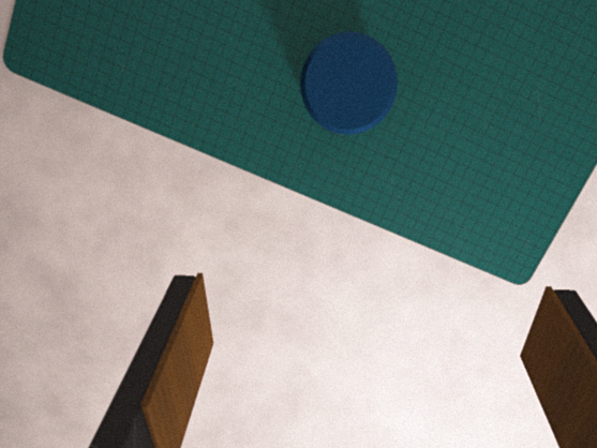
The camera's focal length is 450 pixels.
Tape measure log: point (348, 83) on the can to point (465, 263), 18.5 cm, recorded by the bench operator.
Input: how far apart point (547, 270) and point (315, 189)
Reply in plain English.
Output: The direct distance between point (547, 270) and point (315, 189) works out to 20 cm.
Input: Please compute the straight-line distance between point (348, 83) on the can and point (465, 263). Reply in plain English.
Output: Straight-line distance, point (348, 83) on the can to point (465, 263): 18.5 cm.
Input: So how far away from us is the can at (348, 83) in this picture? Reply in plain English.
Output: Measured from the camera, the can at (348, 83) is 25.5 cm away.
